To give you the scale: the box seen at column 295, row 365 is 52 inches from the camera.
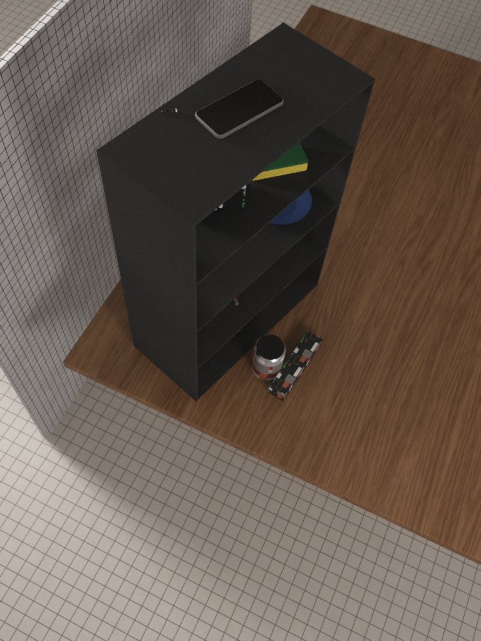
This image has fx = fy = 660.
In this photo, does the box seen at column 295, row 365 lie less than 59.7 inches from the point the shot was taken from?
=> Yes
